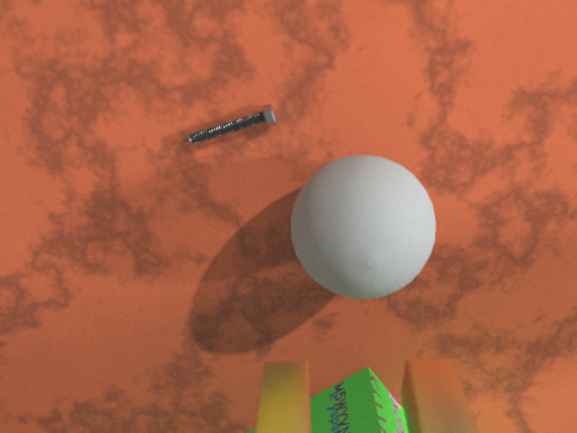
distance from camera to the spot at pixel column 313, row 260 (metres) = 0.147
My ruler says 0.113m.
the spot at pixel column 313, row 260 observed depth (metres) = 0.113
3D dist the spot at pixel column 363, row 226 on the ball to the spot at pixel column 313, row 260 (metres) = 0.015
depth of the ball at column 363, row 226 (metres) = 0.105
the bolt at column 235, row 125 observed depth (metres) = 0.127
